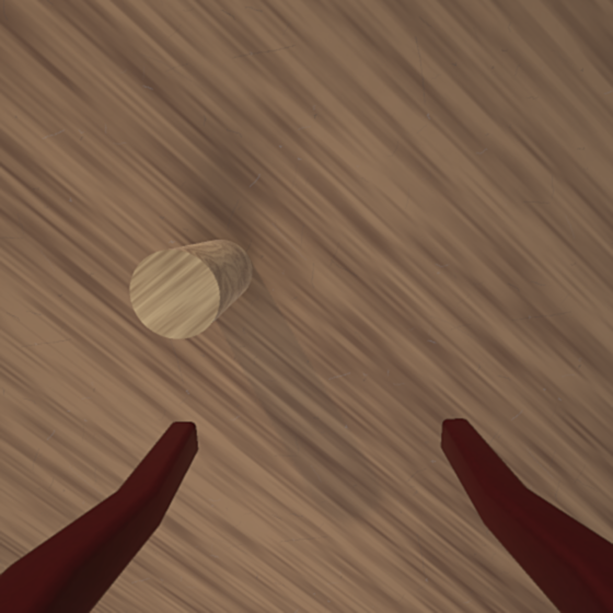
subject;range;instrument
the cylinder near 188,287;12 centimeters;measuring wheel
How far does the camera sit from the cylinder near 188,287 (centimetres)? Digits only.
12
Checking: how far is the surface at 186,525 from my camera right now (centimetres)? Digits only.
21.1
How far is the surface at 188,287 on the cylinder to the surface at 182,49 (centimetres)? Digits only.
10.9
